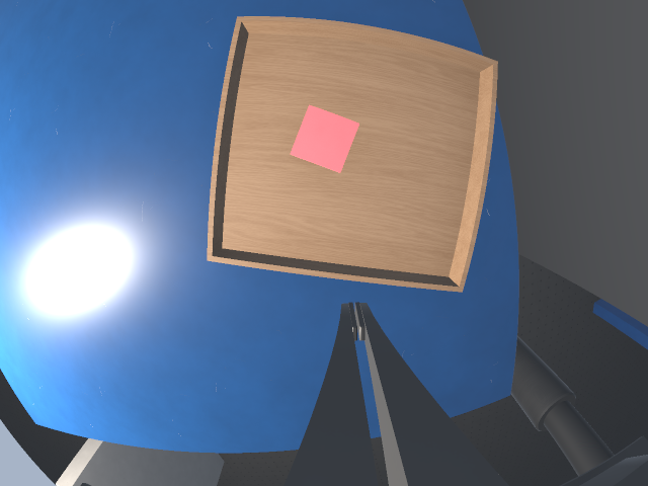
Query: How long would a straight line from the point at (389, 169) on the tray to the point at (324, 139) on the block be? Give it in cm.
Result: 7.7 cm
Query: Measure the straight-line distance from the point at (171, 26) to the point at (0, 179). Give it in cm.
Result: 38.4 cm
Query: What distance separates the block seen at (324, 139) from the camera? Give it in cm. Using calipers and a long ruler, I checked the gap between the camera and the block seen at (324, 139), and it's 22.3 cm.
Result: 22.3 cm
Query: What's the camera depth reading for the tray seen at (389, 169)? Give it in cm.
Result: 26.9 cm
